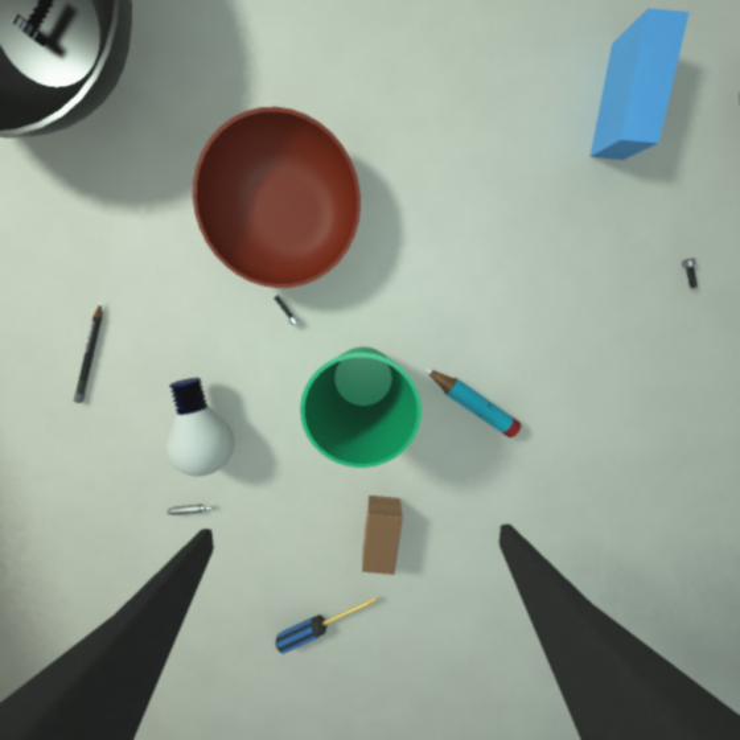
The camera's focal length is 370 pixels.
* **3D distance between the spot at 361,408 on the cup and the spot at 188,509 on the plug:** 204 mm
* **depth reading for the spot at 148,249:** 319 mm
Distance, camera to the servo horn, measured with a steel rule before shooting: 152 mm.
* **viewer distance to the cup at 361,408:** 342 mm
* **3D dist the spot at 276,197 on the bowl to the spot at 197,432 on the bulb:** 206 mm
